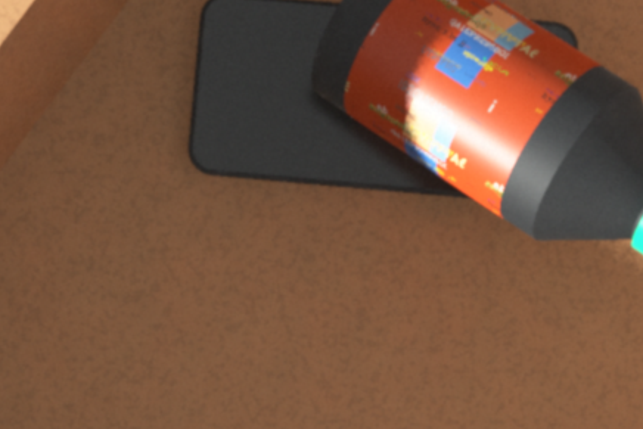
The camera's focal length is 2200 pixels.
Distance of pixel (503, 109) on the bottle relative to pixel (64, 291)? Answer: 7.5in
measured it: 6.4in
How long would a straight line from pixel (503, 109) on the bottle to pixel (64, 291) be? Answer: 6.4in
